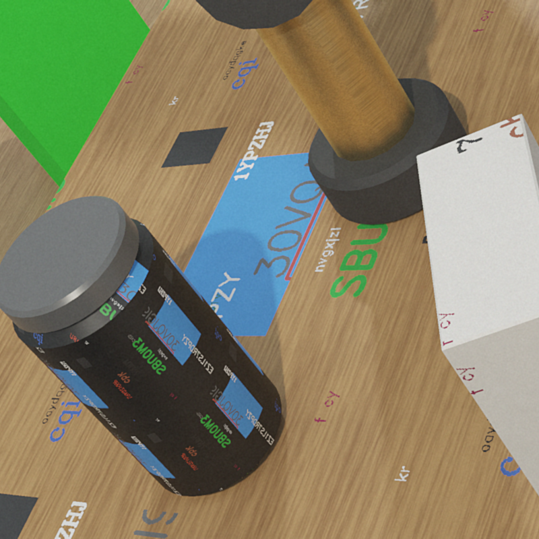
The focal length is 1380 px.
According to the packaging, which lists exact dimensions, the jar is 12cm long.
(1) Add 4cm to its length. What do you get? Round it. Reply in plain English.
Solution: It works out to 16cm.
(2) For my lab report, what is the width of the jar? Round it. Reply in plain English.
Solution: 6cm
